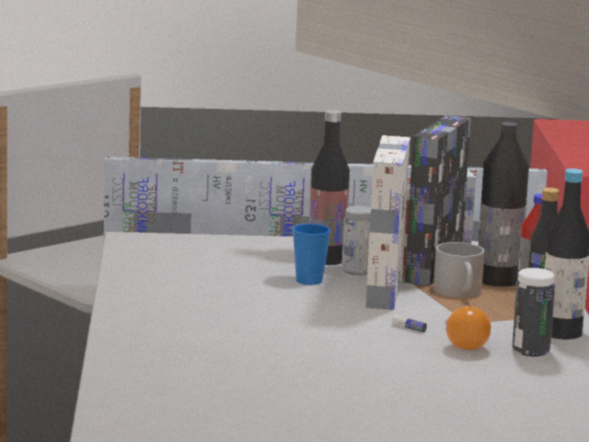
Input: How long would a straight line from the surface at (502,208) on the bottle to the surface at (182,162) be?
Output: Just about 0.76 m.
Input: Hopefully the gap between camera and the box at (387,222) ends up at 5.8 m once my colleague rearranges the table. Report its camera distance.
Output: 3.76 m from the camera.
